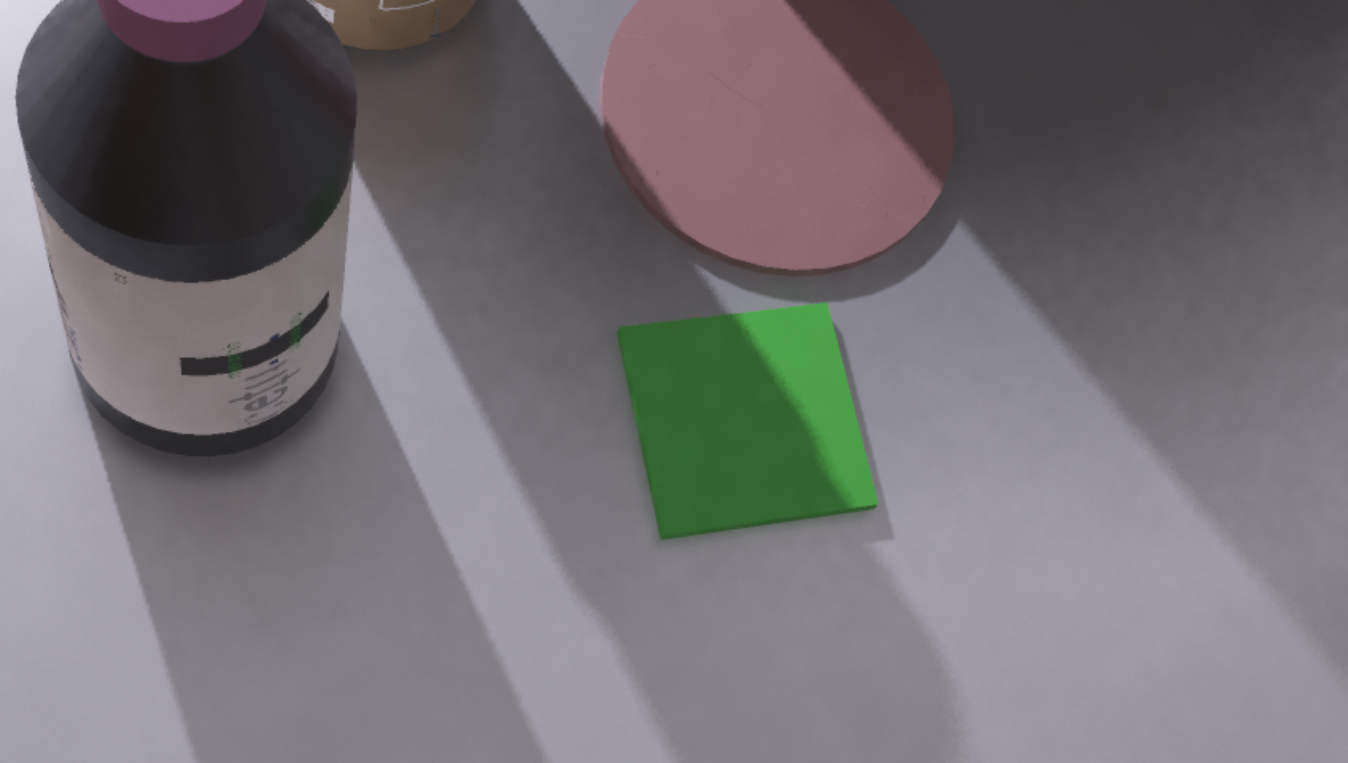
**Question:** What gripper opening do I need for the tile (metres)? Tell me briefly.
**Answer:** The tile has a width of 0.057 metres.

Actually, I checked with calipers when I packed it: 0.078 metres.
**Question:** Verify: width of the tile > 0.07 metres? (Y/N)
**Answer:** Y.

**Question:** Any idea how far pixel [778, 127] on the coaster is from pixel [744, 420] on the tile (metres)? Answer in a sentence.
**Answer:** A string stretched from pixel [778, 127] on the coaster to pixel [744, 420] on the tile would measure 0.12 metres.

